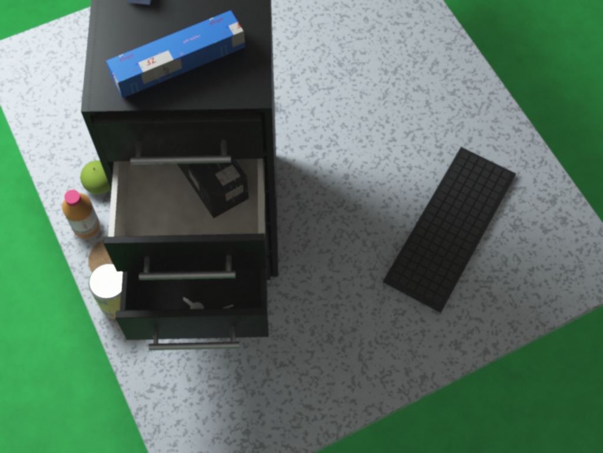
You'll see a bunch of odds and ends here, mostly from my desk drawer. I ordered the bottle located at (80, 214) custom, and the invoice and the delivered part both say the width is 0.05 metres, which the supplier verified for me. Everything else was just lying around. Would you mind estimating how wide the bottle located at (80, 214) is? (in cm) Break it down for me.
Physical size ~ 5.0 cm, as given
Answer: 5.0 cm
